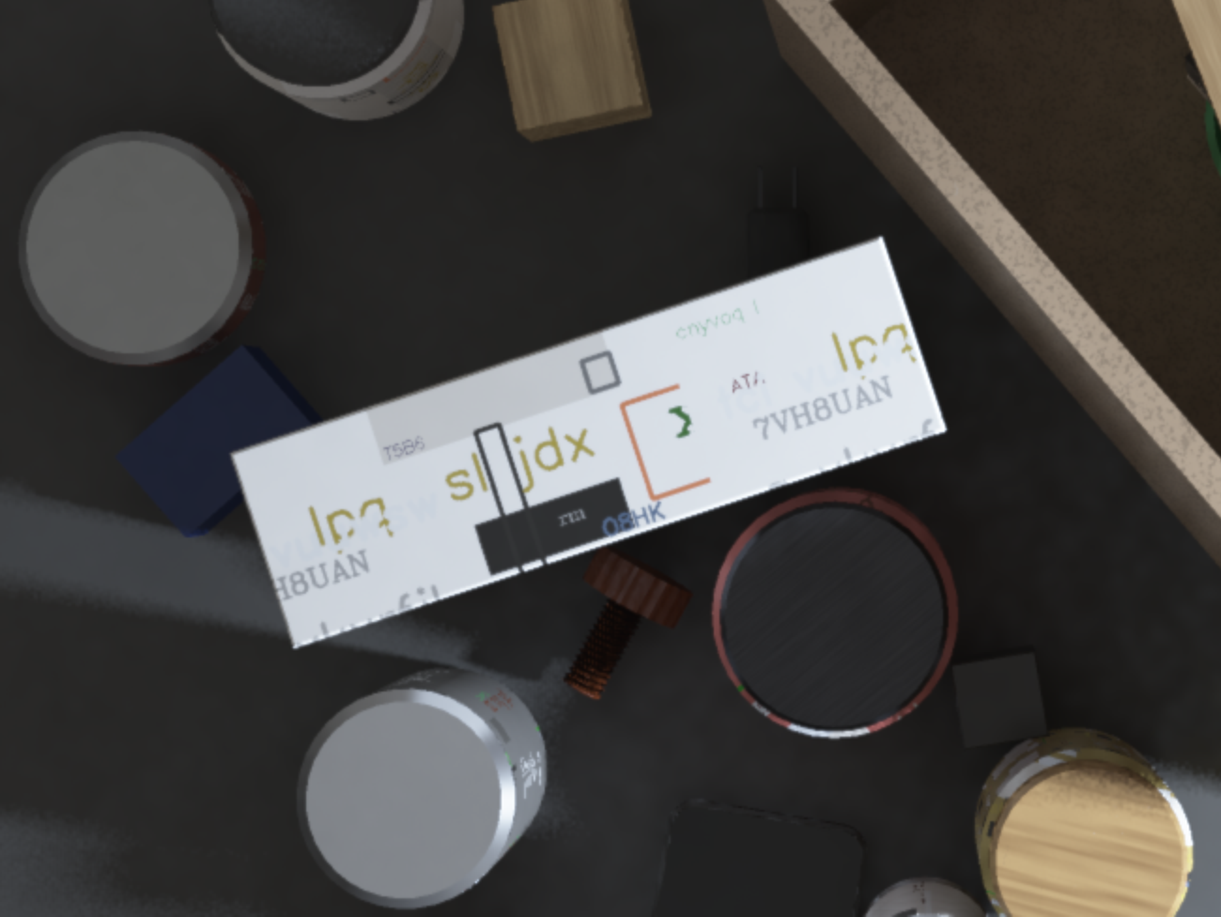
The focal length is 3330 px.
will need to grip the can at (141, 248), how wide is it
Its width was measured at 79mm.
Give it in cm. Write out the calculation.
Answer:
Physical size = 7.9 cm (given)
No estimate is needed, so the answer is 7.9 cm.
